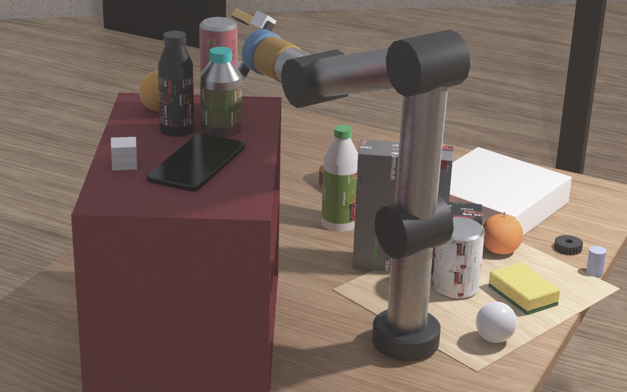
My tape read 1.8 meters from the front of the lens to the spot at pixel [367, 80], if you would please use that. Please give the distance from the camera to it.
Depth: 1.8 meters.
